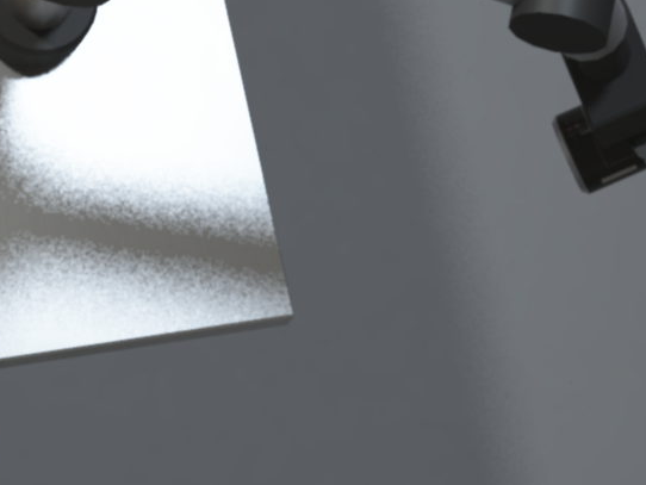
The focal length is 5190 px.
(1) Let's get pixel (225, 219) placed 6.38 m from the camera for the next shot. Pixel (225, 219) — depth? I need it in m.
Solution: 4.02 m
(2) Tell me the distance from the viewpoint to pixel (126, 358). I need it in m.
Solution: 4.83 m
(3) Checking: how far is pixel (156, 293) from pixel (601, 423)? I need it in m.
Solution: 1.04 m
